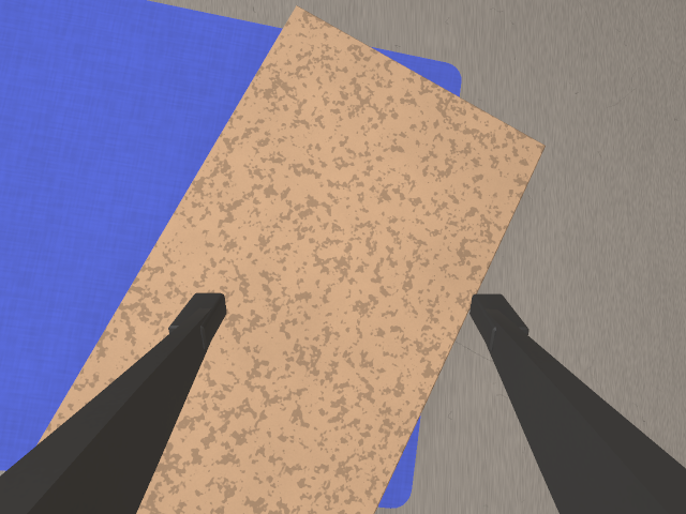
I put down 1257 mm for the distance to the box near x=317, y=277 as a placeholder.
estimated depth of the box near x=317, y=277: 185 mm
